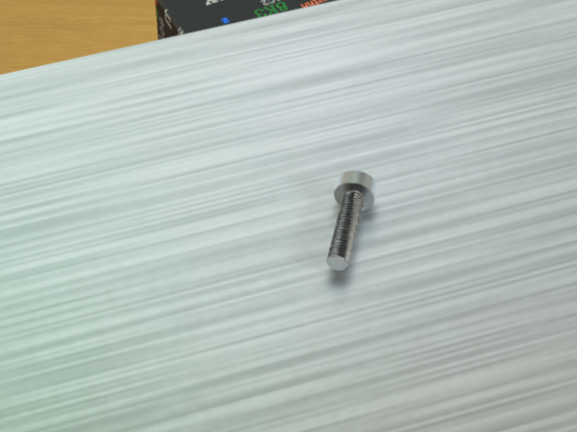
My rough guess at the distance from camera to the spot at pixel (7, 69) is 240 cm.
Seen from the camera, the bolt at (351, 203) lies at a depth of 26.3 cm.
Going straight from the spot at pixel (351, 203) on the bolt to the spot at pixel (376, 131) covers 2.5 cm.
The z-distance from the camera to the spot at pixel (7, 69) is 190.8 cm.
